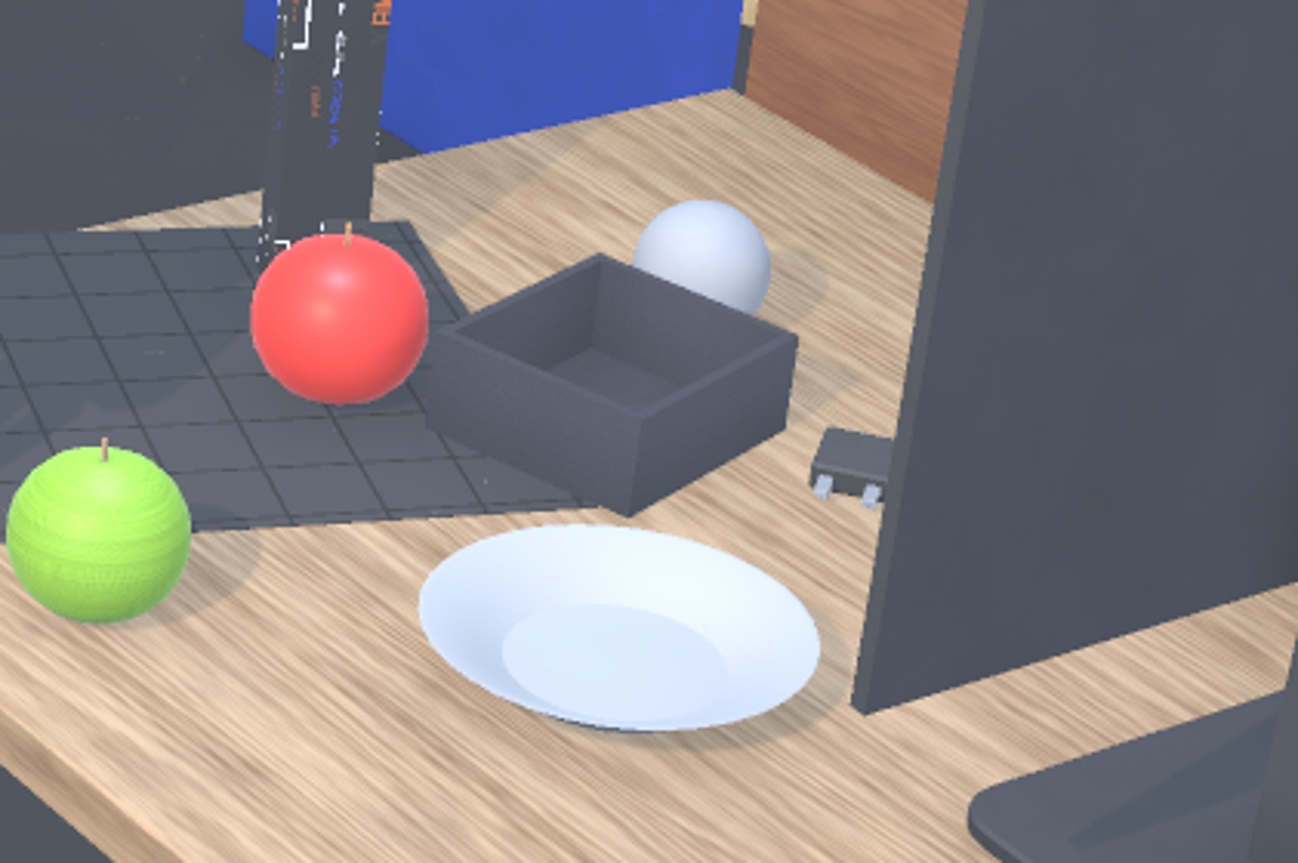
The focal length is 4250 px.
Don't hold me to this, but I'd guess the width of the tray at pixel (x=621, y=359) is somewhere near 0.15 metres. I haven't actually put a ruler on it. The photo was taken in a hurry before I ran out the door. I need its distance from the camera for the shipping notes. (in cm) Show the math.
True size ~ 14.6 cm
Opposite edges: (460, 321), (756, 444)
Apparent size = sqrt((756 - 460)**2 + (444 - 321)**2) = 321 px
Depth = focal length * true size / apparent size = 4250 * 14.6 / 321 = 193.3 cm
